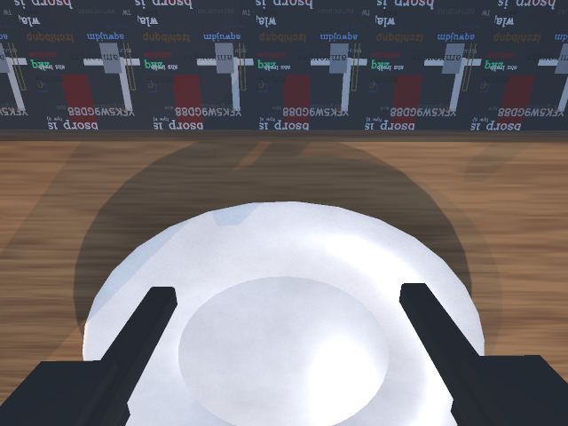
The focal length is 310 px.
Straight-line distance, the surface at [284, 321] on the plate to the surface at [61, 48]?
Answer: Around 86.6 cm.
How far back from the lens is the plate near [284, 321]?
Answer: 18.2 cm or so.
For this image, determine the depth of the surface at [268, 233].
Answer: The camera is 15 cm from the surface at [268, 233].
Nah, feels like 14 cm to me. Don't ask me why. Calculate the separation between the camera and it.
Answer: I'd say 15 cm.
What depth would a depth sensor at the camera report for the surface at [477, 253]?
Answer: Roughly 16.9 cm.
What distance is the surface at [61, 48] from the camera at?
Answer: It's 71.9 cm away.
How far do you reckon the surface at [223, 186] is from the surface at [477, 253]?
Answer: The distance is about 14 cm.
